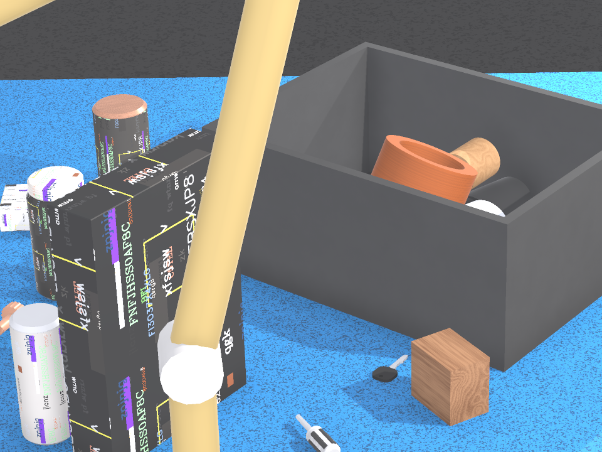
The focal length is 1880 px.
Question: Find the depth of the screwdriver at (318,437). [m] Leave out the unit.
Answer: 1.79

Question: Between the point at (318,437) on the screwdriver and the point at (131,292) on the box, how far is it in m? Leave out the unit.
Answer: 0.23

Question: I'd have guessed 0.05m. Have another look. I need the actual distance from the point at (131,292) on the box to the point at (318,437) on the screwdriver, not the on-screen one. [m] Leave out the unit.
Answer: 0.23

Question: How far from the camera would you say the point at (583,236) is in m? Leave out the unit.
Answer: 1.98

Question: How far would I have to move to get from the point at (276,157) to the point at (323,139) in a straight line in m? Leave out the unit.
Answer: 0.24

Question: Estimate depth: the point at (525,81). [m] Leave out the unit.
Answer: 2.57

